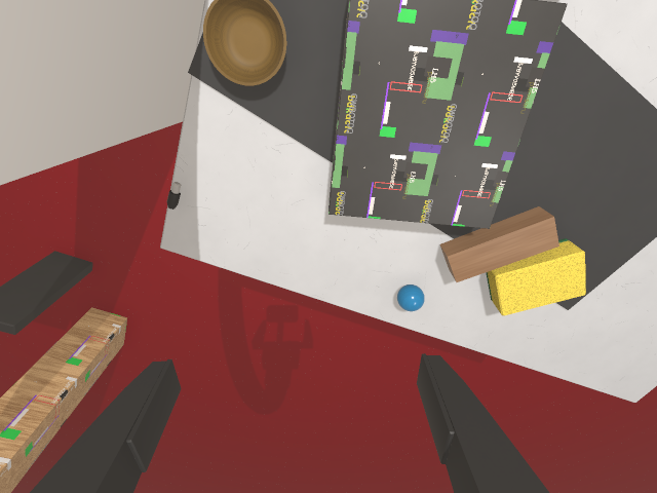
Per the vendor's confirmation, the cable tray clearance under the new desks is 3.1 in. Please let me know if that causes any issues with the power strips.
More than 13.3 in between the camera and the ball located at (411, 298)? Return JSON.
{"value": true}

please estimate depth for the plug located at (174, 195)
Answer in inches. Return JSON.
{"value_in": 17.1}

